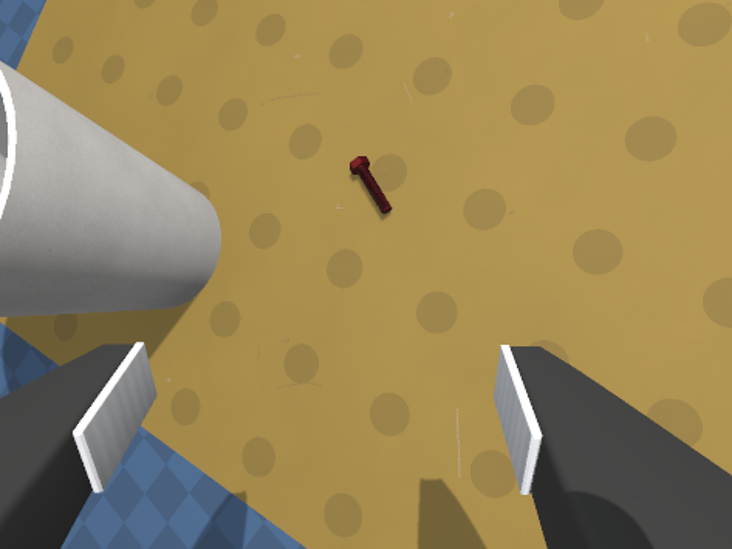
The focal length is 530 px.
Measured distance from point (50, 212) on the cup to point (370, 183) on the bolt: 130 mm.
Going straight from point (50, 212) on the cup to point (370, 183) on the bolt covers 130 mm.
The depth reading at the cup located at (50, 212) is 181 mm.
